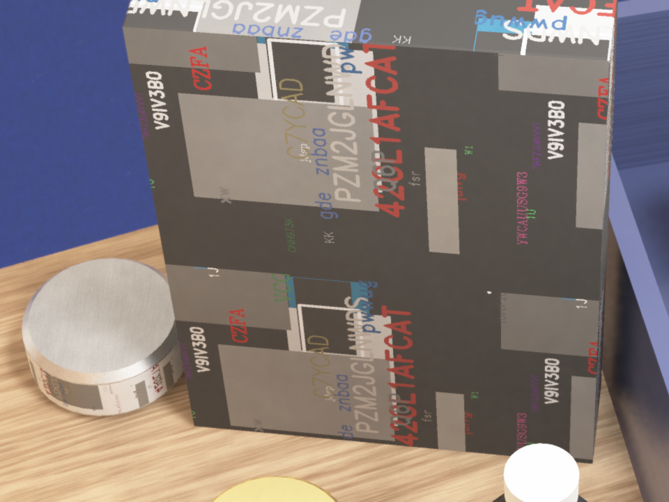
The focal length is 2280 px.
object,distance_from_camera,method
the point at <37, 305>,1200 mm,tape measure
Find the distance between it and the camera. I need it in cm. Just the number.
120
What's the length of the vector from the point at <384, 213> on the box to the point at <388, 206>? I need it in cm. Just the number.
0.6
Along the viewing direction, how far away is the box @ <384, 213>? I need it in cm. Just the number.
103.5
